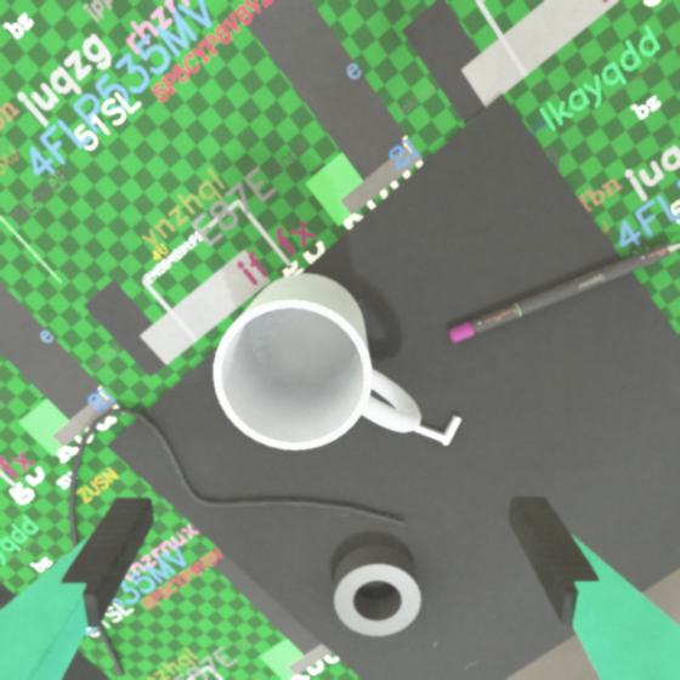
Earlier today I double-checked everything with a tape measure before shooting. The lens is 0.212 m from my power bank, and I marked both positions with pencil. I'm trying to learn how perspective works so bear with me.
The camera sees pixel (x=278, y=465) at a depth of 0.333 m.
